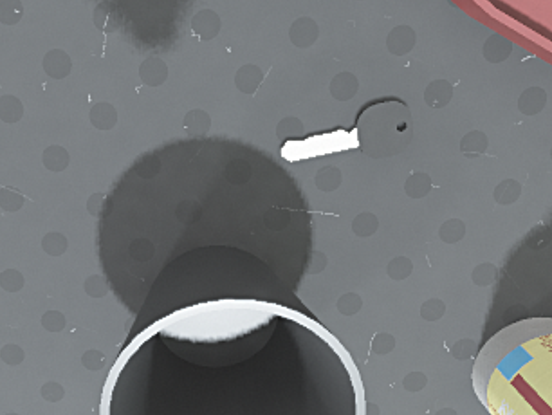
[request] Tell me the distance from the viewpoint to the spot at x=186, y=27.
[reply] 0.244 metres.
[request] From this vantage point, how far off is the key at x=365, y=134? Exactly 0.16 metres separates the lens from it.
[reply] 0.16 metres.
